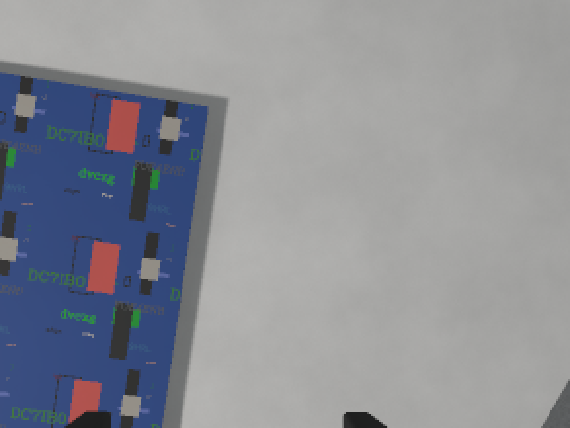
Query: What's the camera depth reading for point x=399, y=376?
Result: Roughly 14.9 in.
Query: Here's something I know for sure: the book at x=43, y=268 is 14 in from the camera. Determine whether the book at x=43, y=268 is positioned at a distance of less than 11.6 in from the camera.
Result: No.
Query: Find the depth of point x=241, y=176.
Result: Roughly 15.1 in.
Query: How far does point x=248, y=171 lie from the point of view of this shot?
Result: Roughly 15.1 in.
